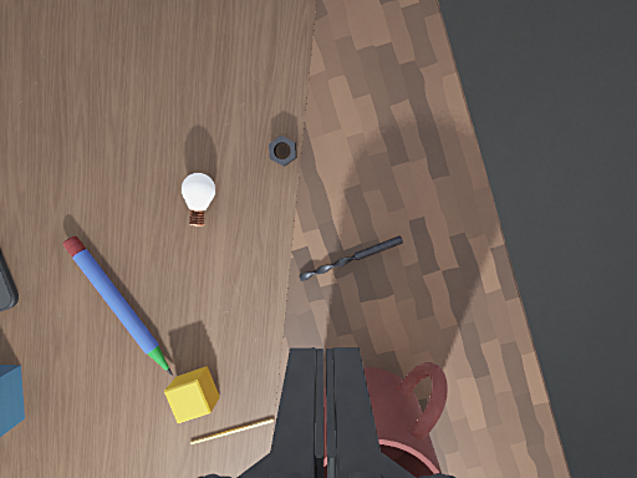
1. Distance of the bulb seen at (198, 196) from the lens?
33.9 cm
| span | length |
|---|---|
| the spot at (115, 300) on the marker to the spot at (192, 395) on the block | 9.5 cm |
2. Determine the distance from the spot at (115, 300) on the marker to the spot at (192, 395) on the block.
9.5 cm
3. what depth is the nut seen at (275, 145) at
34.4 cm
